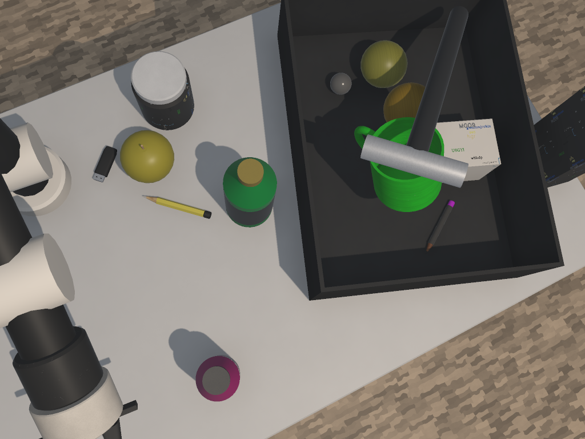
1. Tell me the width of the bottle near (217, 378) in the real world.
roughly 5.2 centimetres
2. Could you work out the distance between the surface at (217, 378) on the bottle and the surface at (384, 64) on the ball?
roughly 47.3 centimetres
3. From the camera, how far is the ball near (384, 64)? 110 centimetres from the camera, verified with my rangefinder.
110 centimetres
